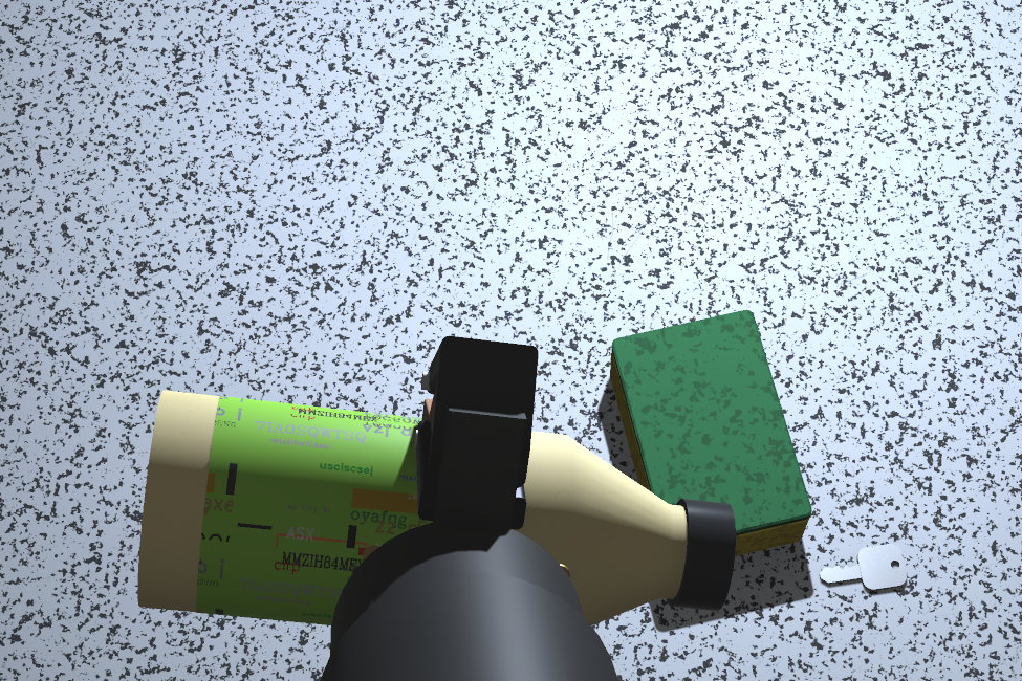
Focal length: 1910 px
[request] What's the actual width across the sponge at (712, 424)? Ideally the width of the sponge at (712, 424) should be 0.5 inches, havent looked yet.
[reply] 2.8 inches
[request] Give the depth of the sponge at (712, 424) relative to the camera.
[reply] 33.8 inches
